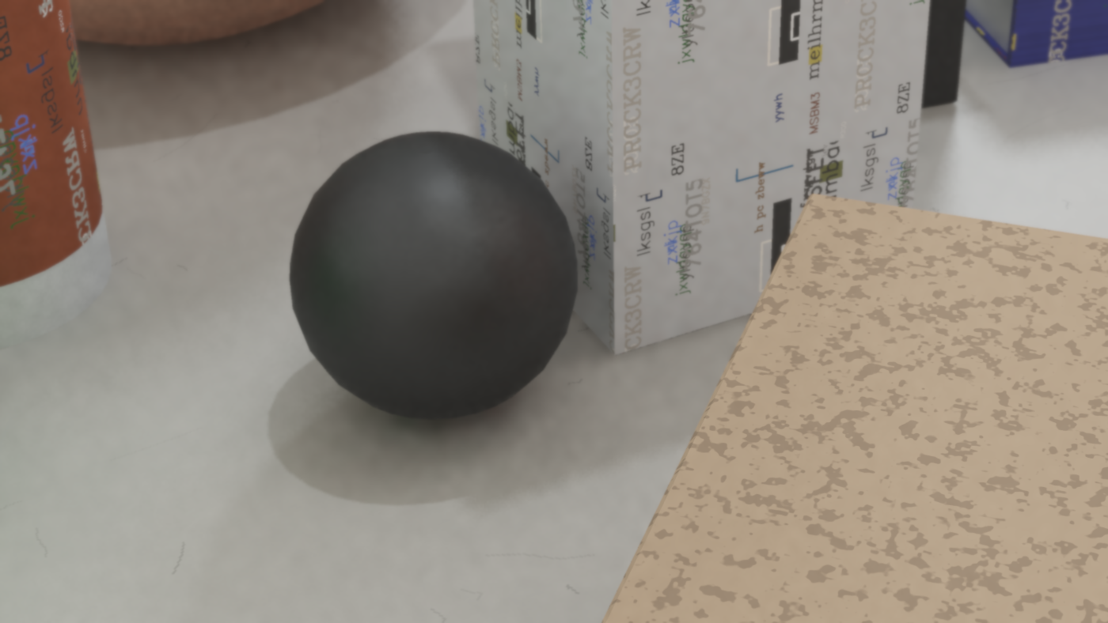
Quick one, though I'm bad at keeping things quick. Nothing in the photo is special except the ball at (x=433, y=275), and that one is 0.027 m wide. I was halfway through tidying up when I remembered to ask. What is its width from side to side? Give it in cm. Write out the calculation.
Real size ≈ 2.7 cm, as given
No estimate is needed, so the answer is 2.7 cm.
